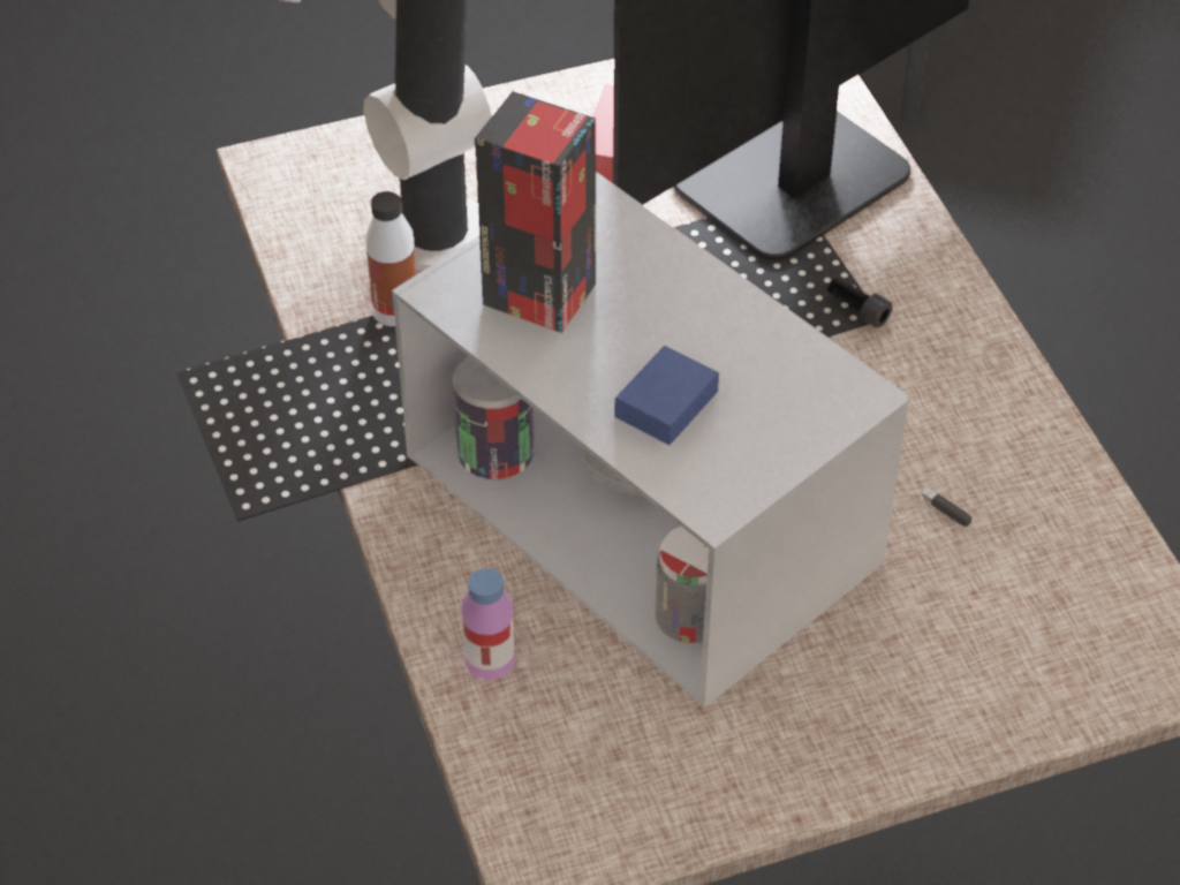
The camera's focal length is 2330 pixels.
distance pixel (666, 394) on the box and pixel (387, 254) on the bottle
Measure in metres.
0.44 metres

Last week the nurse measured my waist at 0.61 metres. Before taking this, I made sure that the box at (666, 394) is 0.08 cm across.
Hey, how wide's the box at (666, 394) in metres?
I think there's been a mix-up: it looks like 0.08 metres, not 0.08 cm.

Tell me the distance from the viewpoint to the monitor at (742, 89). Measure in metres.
2.32 metres

